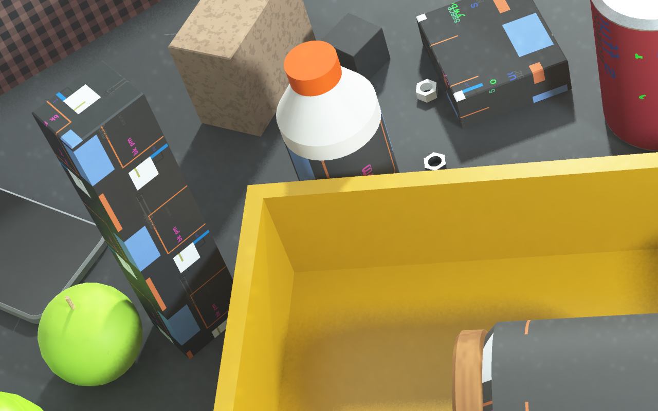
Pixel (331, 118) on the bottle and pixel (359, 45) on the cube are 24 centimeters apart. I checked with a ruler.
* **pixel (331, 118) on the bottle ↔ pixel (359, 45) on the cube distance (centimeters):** 24
